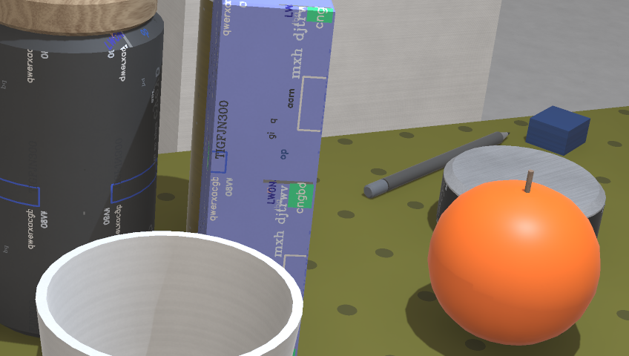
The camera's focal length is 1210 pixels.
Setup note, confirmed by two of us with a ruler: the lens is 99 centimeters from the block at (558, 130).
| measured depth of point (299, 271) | 61 centimeters |
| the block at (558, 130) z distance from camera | 99 centimeters |
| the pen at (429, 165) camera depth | 92.9 centimeters |
